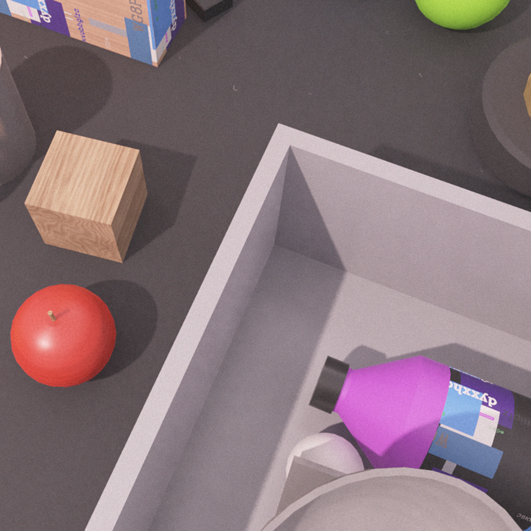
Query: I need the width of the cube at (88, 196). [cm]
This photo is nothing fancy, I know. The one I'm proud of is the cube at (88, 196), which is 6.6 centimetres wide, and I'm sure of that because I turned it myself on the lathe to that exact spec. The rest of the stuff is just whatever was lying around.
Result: 6.6 centimetres
